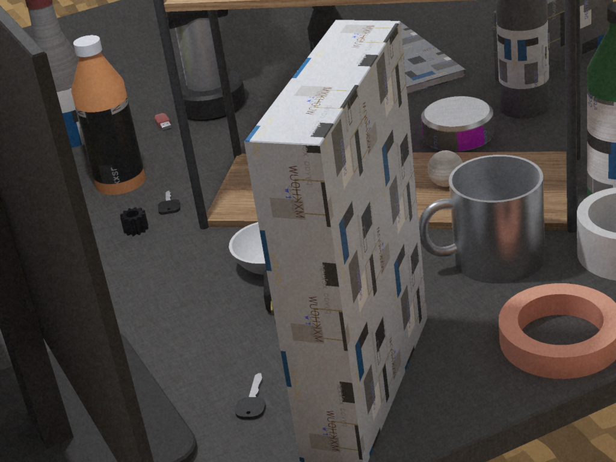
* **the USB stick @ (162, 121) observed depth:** 61 inches
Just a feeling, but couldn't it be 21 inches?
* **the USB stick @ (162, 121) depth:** 61 inches
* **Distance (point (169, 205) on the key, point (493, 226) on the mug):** 16 inches
